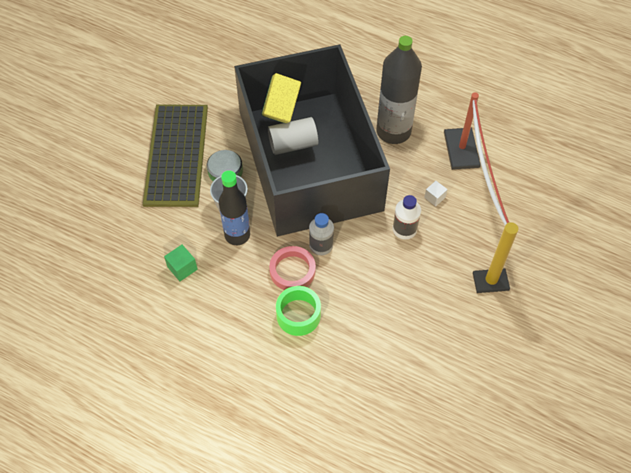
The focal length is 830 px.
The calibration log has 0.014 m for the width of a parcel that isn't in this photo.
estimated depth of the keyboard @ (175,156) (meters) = 2.02
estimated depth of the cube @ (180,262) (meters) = 1.82
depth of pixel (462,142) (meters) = 2.01
